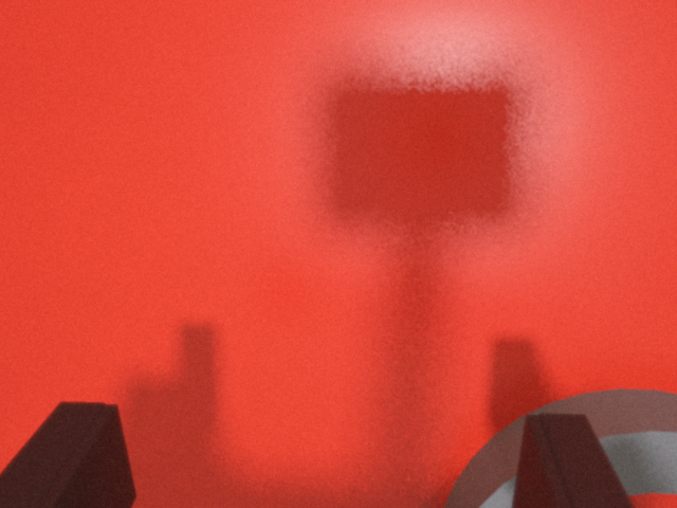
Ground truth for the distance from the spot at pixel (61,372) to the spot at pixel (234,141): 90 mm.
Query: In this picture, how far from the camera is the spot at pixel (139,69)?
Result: 161 mm from the camera.
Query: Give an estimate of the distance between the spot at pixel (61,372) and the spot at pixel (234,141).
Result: According to the information above, 90 mm.
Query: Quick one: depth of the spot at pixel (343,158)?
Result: The depth is 157 mm.
